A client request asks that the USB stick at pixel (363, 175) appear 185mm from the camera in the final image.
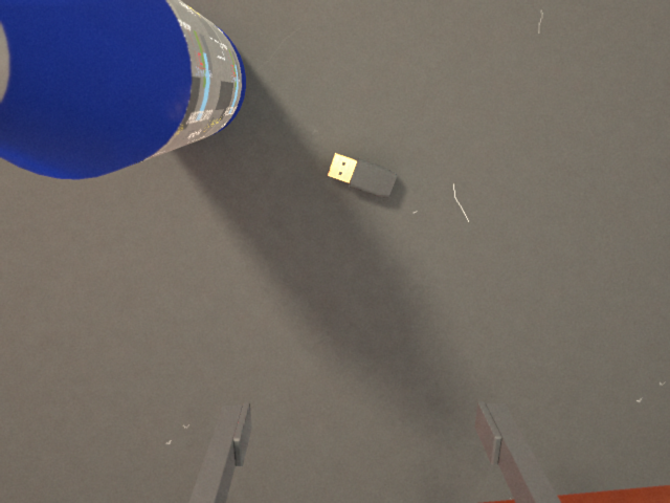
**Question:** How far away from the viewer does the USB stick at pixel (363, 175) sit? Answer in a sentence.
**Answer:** The camera is 237mm from the USB stick at pixel (363, 175).

